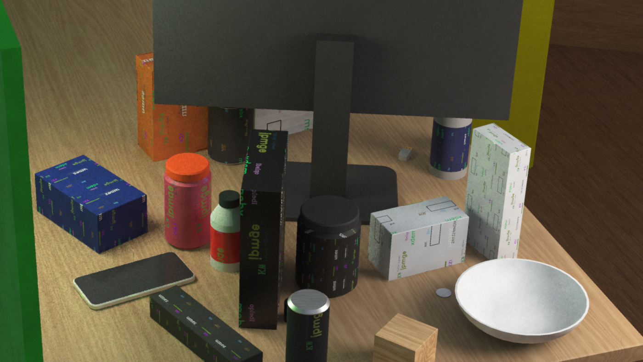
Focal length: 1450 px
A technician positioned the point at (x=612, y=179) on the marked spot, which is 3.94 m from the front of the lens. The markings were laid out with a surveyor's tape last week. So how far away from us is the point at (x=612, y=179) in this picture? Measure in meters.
That's 3.94 m.
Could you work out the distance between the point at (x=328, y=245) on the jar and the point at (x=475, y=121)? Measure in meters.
I get 1.99 m.
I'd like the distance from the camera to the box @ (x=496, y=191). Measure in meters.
The camera is 2.08 m from the box @ (x=496, y=191).
